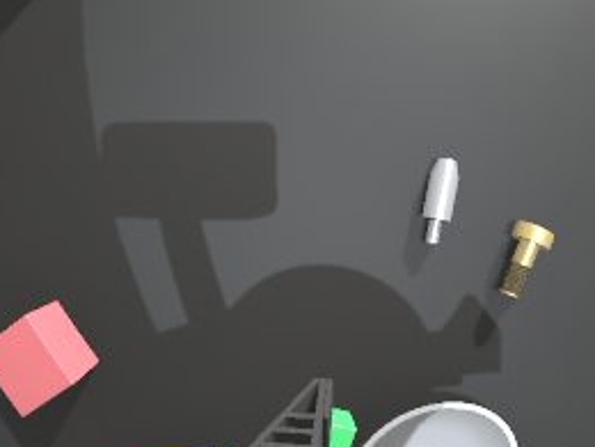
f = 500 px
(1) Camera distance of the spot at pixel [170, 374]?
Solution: It's roughly 215 mm from the lens.
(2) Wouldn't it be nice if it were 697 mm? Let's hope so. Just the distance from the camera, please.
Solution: It's about 215 mm away.
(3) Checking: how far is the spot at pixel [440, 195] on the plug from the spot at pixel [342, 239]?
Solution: That's roughly 46 mm.
